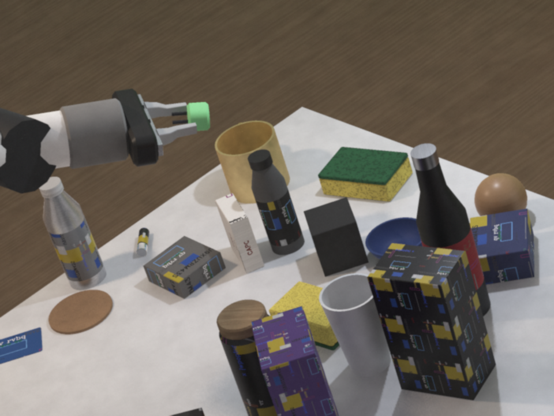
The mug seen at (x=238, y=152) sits 2.6 m from the camera.
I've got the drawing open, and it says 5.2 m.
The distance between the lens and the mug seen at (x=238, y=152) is 5.2 m.
